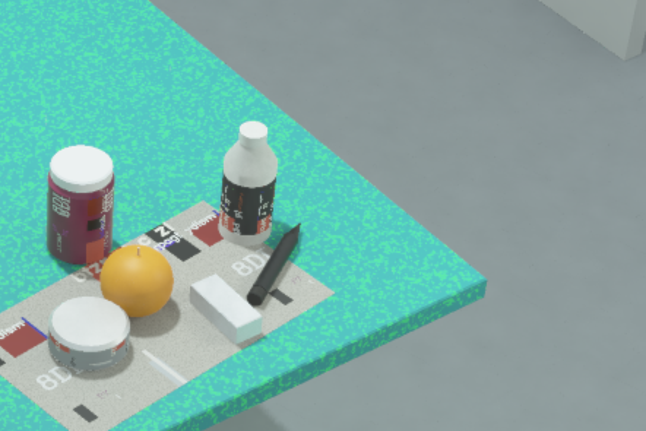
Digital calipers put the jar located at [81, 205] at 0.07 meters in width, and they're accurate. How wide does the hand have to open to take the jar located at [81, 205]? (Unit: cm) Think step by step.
Actual size ≈ 7.0 cm (from the question)
So the width is 7.0 cm.
